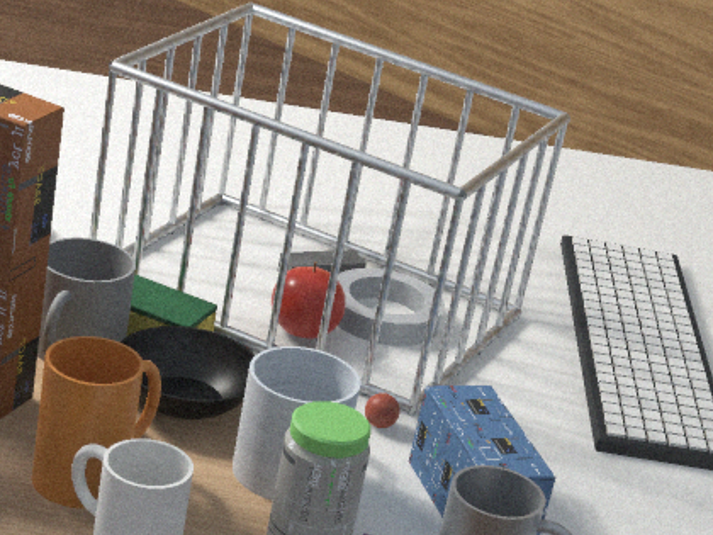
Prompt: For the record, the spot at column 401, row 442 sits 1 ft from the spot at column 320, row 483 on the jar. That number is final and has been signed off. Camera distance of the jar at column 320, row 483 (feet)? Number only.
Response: 5.8

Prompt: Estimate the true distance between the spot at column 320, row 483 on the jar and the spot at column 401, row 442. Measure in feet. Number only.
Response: 1

